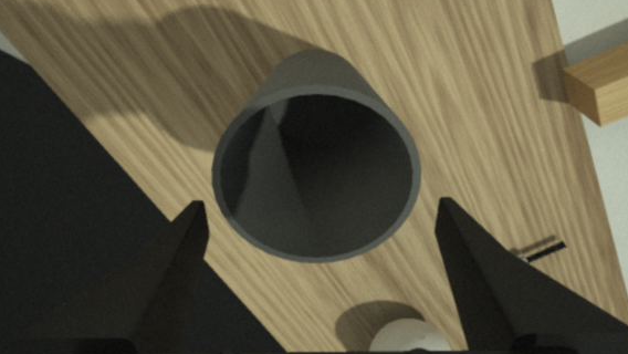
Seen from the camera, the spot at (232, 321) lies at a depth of 56.5 inches.
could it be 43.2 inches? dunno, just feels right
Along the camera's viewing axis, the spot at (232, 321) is 56.5 inches out.
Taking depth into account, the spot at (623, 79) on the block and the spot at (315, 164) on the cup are 5.5 inches apart.
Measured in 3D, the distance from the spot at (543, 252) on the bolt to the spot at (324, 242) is 6.4 inches.
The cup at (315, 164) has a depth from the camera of 8.6 inches.
